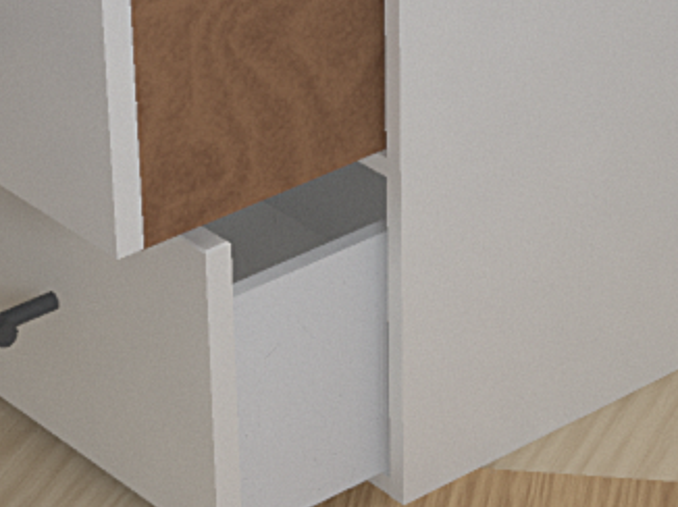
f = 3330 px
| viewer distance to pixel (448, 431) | 1.36 m |
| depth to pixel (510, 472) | 1.38 m |
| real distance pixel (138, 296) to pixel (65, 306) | 0.06 m |
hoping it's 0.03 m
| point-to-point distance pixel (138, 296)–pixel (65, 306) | 0.06 m |
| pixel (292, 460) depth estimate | 1.32 m |
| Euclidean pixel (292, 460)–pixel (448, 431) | 0.07 m |
